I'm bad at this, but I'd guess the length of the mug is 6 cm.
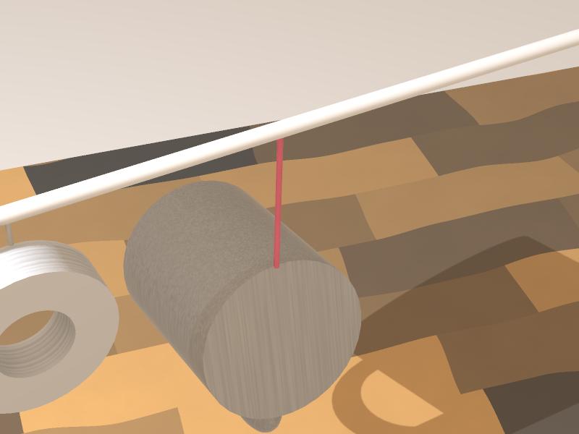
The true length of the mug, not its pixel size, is 12 cm.
